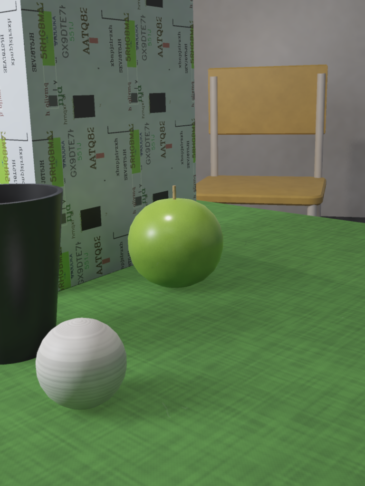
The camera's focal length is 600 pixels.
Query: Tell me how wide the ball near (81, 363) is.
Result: About 1.6 in
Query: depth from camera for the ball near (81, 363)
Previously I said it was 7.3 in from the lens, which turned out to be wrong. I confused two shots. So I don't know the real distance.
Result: About 10.5 in
